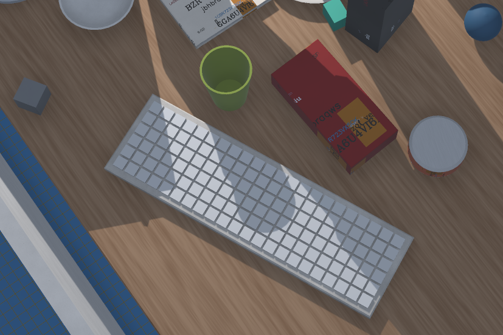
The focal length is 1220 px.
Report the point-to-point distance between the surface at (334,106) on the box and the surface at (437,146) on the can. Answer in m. Approximately 0.16 meters
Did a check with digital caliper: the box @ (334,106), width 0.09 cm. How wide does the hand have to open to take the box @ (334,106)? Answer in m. About 0.09 meters, going by the photo. Is 0.09 cm a typo?
